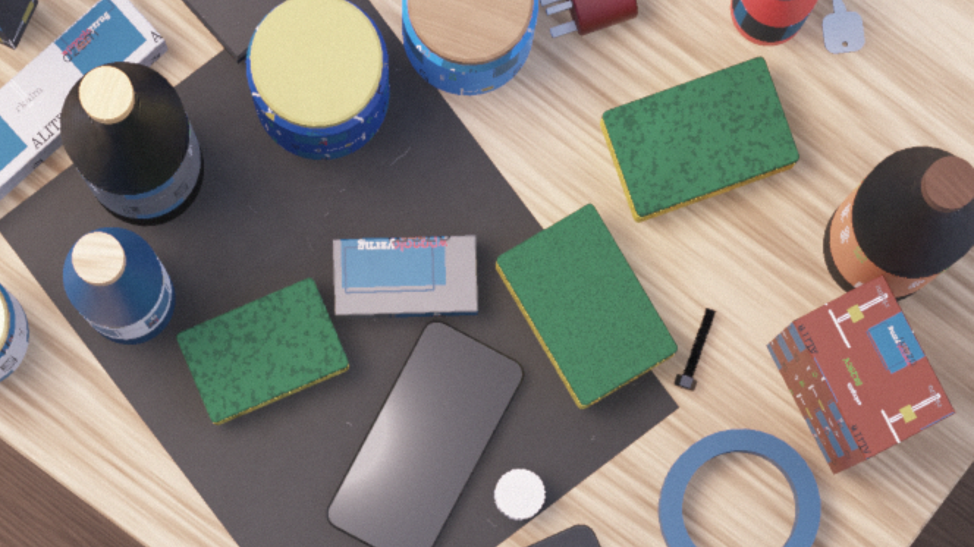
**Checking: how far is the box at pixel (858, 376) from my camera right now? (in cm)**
212

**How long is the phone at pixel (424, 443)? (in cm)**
15

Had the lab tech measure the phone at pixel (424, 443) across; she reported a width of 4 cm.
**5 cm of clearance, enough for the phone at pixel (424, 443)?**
Yes.

